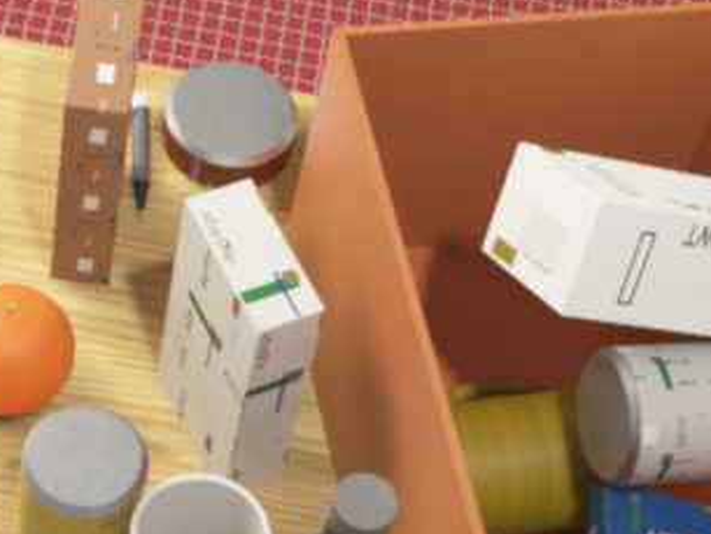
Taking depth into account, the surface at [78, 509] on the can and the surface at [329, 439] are 0.22 metres apart.
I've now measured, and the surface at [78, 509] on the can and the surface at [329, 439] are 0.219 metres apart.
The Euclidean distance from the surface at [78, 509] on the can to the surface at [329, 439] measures 0.219 metres.
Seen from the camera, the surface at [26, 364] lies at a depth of 1.254 metres.
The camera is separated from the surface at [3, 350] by 1.251 metres.
